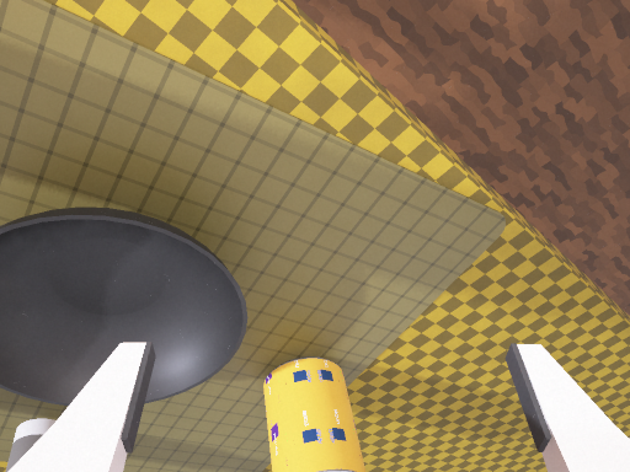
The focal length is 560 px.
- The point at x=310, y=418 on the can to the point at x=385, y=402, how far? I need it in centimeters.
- 14.9 centimetres
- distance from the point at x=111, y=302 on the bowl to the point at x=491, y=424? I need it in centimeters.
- 45.5 centimetres
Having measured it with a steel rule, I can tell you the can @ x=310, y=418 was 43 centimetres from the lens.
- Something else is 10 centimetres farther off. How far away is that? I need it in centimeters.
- 53 centimetres
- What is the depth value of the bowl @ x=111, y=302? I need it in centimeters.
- 39.2 centimetres
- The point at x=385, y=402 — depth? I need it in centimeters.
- 55.2 centimetres
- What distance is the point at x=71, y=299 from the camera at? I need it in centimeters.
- 38.3 centimetres
